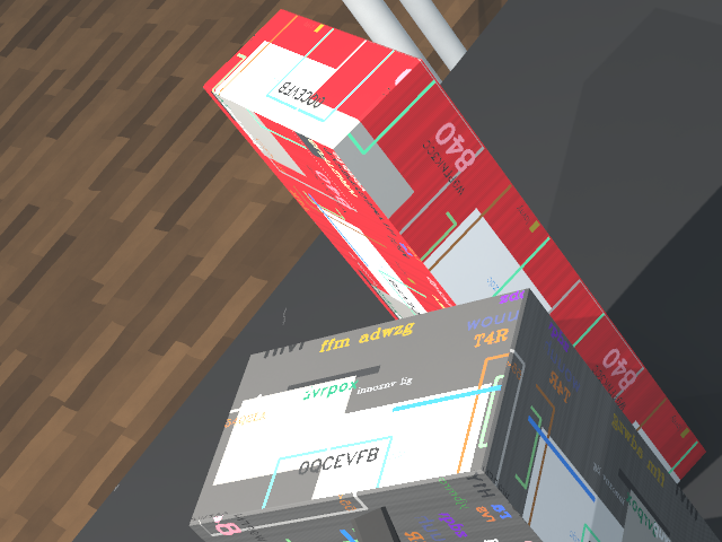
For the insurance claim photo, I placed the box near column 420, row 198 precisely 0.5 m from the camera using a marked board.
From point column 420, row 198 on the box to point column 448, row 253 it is 0.02 m.
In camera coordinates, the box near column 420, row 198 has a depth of 0.5 m.
